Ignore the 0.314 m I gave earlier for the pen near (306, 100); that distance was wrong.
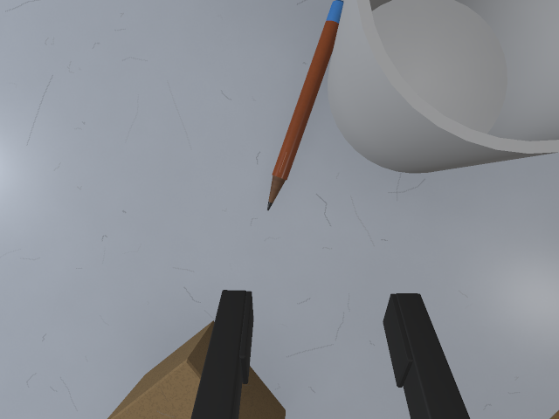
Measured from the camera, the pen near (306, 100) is 0.185 m away.
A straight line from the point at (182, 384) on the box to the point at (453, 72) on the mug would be 0.186 m long.
